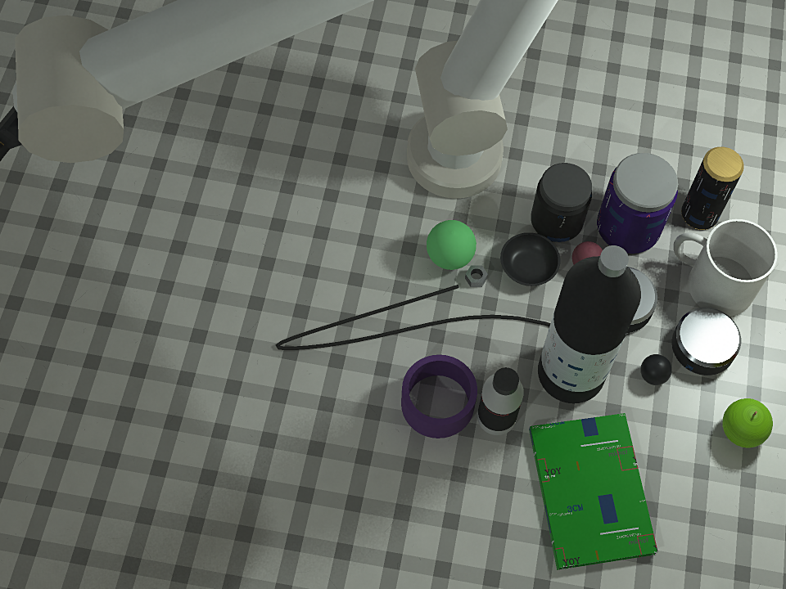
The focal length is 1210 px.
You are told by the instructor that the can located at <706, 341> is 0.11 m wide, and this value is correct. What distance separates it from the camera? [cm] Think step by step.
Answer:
Actual size ~ 11.0 cm (as stated)
Edges: (679, 323), (733, 359)
Apparent size = sqrt((733 - 679)**2 + (359 - 323)**2) = 65 px
Depth = focal length * actual size / apparent size = 1210 * 11.0 / 65 = 204.8 cm
